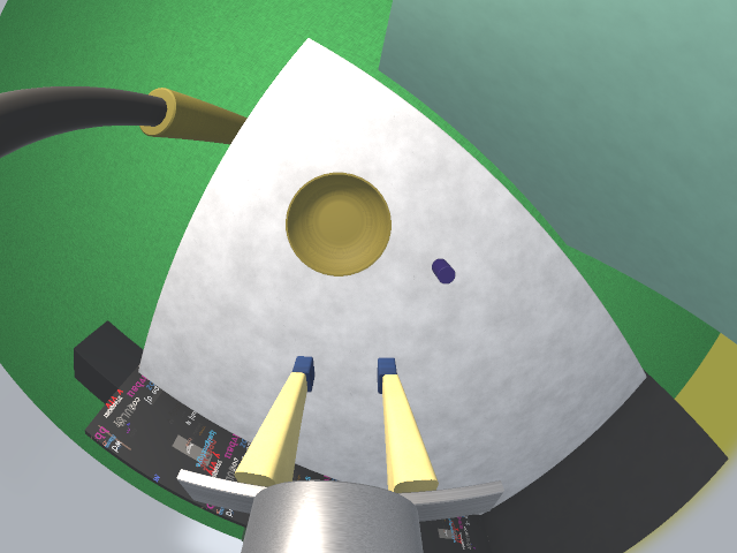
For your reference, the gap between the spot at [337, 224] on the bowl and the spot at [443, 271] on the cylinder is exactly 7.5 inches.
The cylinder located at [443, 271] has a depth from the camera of 18.9 inches.
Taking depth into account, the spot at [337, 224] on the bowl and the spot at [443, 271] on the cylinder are 7.5 inches apart.
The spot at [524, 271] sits 21.1 inches from the camera.
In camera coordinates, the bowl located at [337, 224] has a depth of 19.3 inches.
